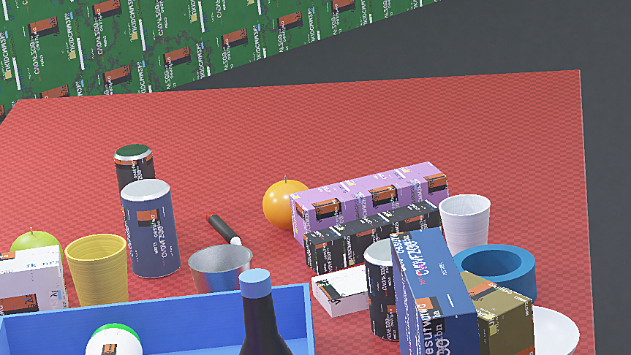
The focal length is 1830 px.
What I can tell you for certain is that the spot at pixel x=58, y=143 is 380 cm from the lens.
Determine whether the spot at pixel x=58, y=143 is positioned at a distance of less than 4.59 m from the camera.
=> Yep
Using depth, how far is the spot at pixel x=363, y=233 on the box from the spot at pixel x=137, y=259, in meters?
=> I get 0.39 m.
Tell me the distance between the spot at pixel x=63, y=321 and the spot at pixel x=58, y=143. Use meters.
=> 0.98 m
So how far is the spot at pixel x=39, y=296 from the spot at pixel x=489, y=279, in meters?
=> It comes to 0.74 m.
